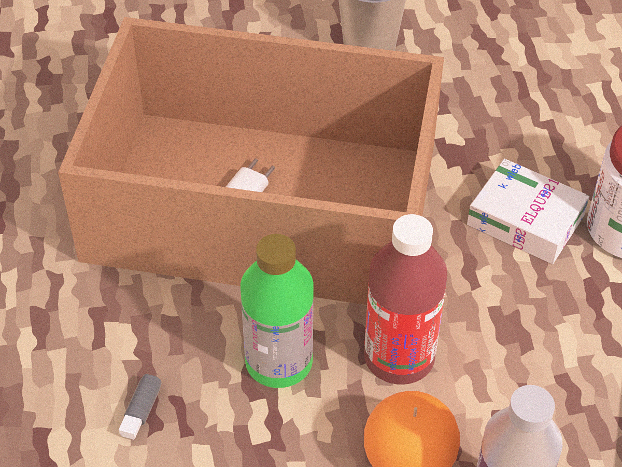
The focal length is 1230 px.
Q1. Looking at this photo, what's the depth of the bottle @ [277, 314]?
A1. 94.9 centimetres

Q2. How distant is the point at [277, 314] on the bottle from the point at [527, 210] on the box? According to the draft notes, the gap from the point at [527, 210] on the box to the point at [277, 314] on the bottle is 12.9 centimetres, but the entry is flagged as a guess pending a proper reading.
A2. 29.1 centimetres

